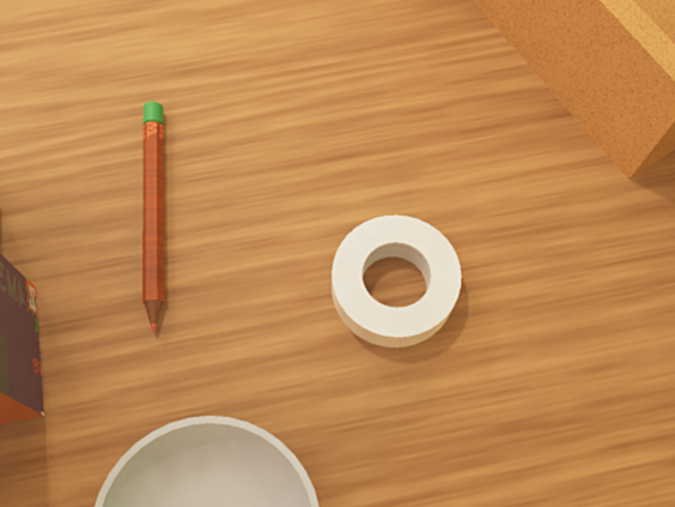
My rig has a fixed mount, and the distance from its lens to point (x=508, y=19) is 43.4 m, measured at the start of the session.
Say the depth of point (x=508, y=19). 43.4 m can't be right. It looks like about 43.4 centimeters.
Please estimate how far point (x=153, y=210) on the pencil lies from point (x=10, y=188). Around 7.8 centimeters, point to point.
